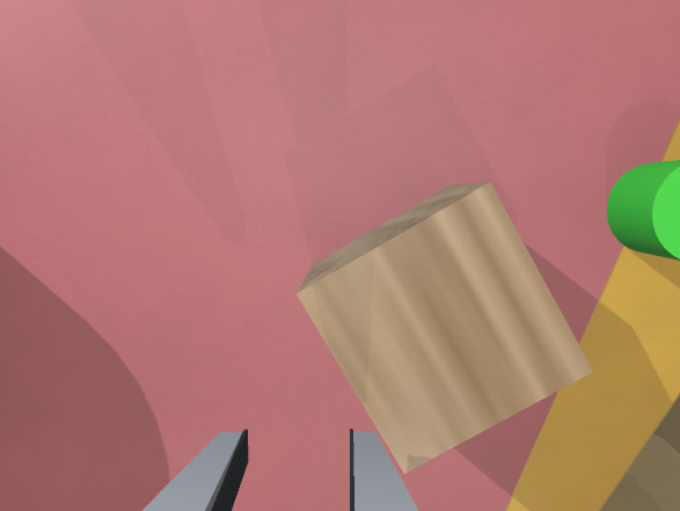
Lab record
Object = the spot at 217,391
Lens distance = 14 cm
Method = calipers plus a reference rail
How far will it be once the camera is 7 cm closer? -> 7 cm
